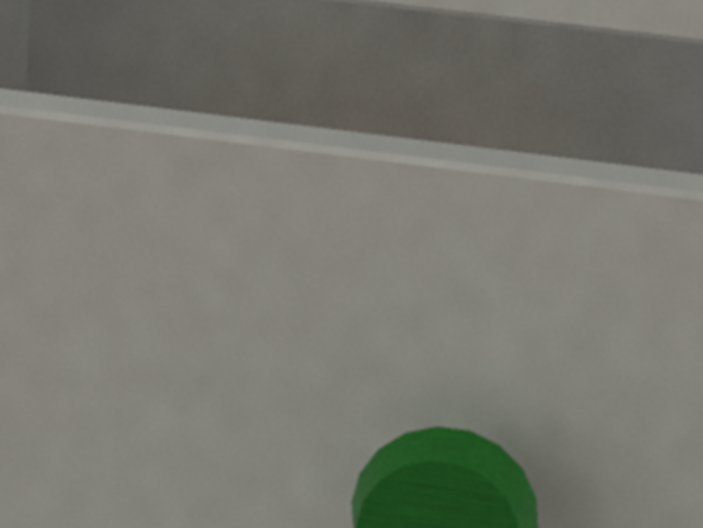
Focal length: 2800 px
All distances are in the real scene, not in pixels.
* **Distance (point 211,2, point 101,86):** 3.6 centimetres
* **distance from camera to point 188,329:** 43.1 centimetres
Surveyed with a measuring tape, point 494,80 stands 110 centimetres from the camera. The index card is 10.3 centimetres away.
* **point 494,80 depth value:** 110 centimetres
